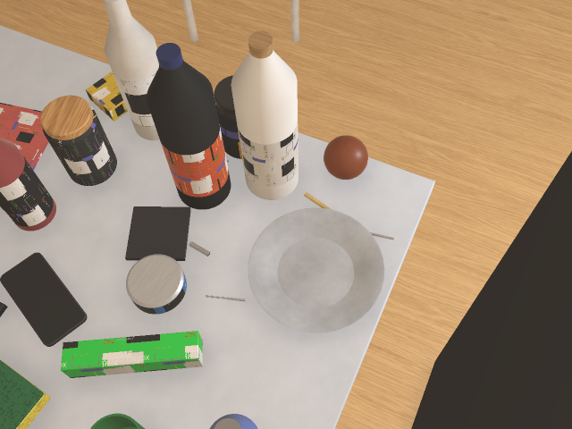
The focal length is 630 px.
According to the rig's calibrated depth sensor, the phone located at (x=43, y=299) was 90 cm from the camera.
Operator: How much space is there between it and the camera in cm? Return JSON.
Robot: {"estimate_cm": 90}
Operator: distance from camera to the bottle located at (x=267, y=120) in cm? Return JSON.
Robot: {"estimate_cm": 80.3}
